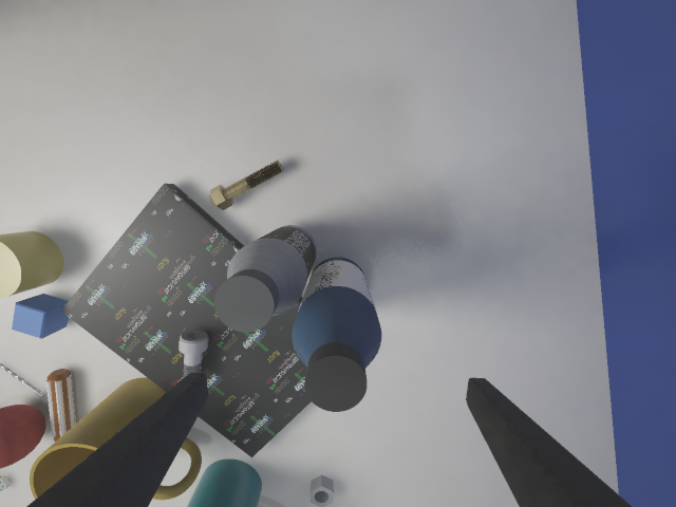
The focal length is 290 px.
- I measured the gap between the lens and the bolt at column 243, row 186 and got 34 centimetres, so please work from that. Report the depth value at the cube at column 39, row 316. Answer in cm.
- The depth is 35.4 centimetres.
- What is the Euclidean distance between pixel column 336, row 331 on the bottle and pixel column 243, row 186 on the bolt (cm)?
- I get 21.6 centimetres.
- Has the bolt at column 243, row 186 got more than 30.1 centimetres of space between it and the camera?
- Yes.
